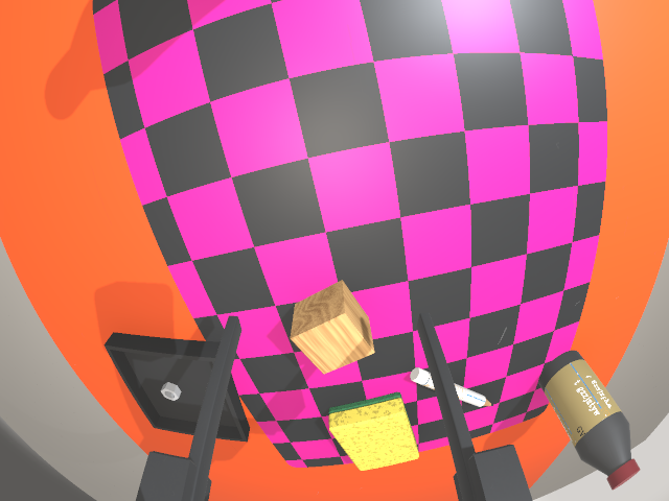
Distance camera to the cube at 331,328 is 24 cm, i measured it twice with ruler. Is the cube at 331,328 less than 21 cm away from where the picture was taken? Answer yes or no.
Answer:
no
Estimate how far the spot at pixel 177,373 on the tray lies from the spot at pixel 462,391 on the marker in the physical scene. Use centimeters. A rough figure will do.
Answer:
Straight line: 35 cm.
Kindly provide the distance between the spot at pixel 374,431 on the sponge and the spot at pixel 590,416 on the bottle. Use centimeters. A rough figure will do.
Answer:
27 cm
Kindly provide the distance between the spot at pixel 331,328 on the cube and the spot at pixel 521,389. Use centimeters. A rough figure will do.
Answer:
I get 34 cm.
